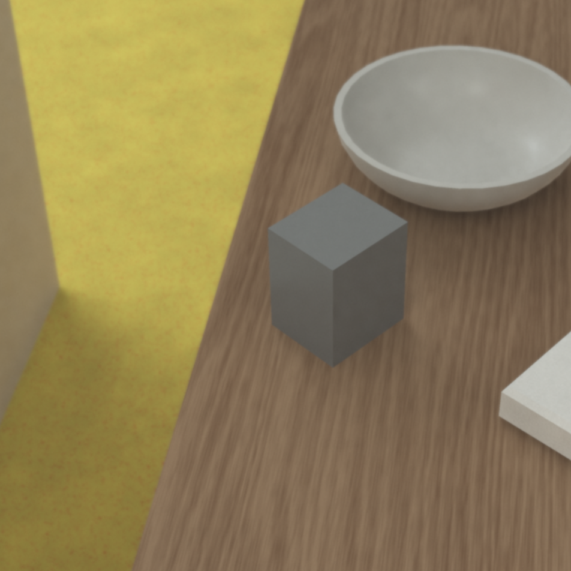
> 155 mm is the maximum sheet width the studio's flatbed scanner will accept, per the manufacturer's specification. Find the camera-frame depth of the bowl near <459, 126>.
About 565 mm.
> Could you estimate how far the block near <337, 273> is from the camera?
About 442 mm.
